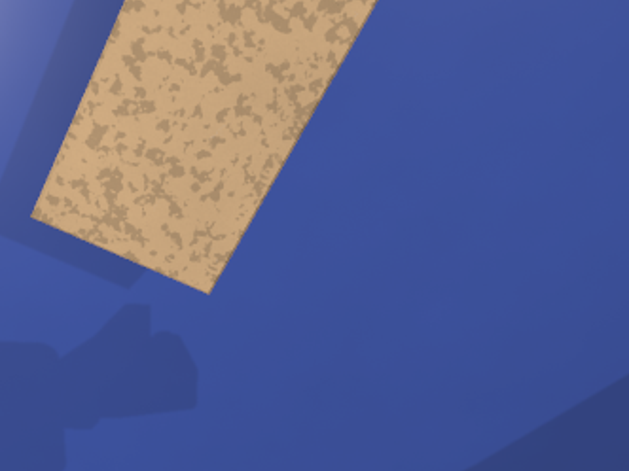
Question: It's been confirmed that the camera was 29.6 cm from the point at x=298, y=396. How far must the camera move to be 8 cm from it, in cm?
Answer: 21.6 cm

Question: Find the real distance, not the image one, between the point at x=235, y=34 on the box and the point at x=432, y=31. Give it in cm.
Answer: Roughly 9.2 cm

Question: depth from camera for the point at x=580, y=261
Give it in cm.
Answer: Roughly 28.9 cm

